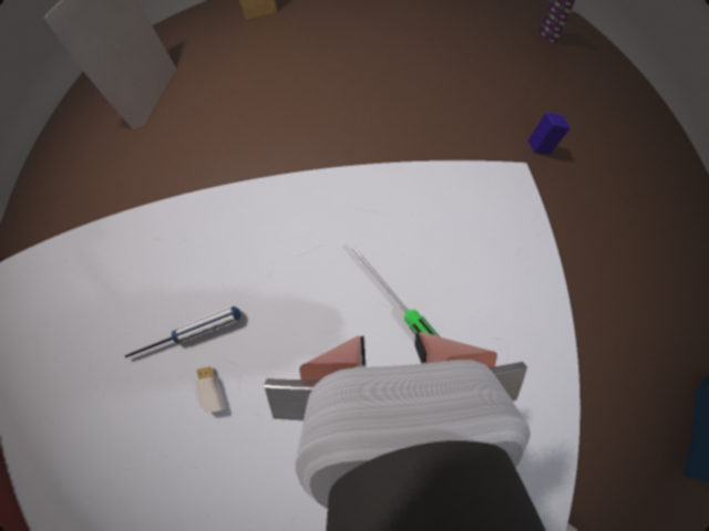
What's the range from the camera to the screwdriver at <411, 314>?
Approx. 193 mm
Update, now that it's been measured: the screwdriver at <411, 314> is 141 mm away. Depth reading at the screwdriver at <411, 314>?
141 mm
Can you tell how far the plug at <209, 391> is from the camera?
Approx. 133 mm
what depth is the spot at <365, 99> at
Approx. 842 mm
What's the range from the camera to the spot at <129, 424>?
Approx. 131 mm
